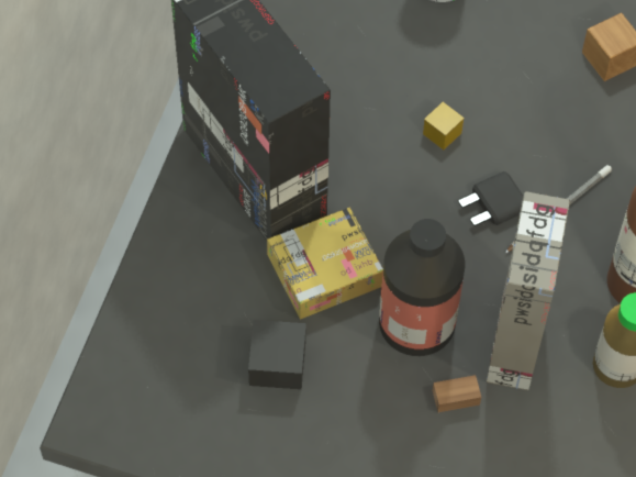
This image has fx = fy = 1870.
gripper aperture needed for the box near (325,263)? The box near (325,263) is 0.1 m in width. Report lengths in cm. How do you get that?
Real size ≈ 10.0 cm (from the question)
There's nothing to calculate: the width is 10.0 cm.
